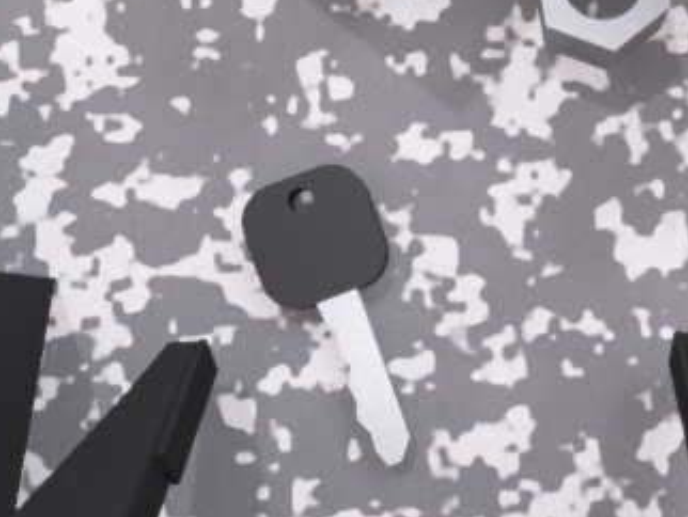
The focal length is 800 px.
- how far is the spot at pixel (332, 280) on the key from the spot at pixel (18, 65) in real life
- 6.6 cm
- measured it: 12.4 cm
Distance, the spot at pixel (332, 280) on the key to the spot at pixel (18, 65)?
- 12.4 cm
